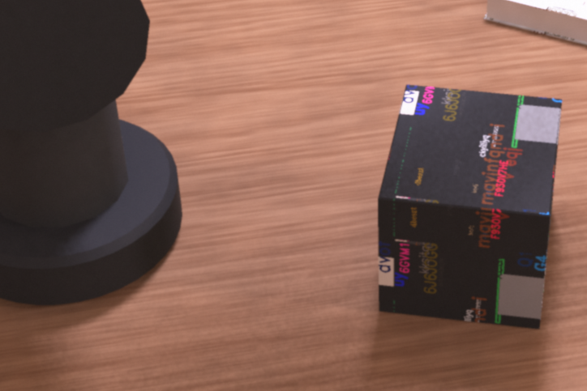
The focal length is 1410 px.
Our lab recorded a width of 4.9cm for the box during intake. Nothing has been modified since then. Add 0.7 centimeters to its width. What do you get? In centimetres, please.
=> 5.6 centimeters
